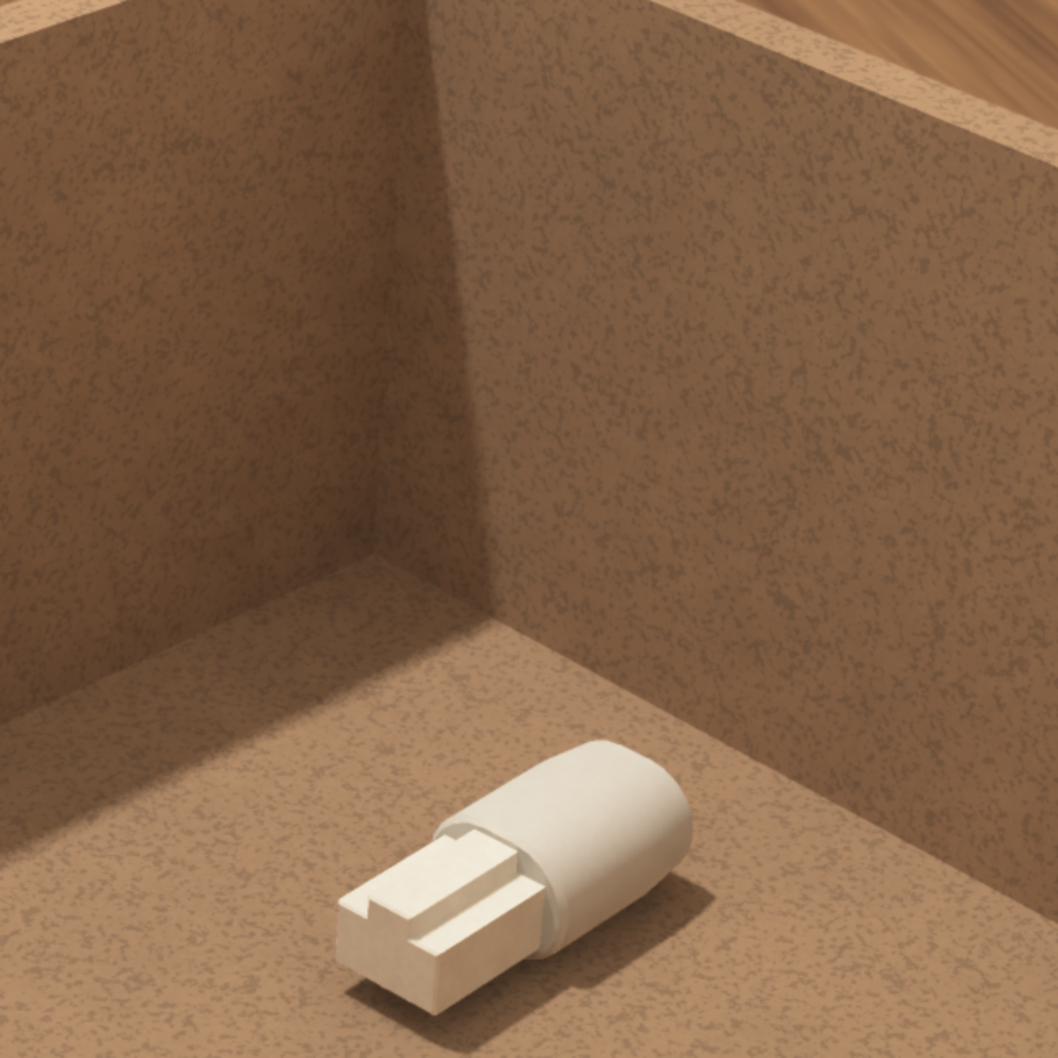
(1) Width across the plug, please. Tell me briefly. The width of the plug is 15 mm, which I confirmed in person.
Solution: 15 mm
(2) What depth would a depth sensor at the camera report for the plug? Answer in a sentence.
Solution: The depth is 387 mm.
